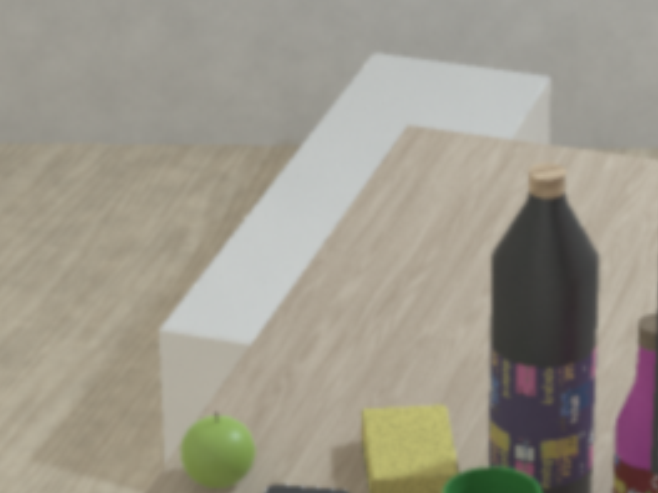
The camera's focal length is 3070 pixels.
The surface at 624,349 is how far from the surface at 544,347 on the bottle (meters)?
roughly 0.35m
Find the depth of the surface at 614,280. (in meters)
roughly 2.92m
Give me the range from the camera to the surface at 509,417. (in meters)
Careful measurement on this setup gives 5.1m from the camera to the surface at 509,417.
5.1m
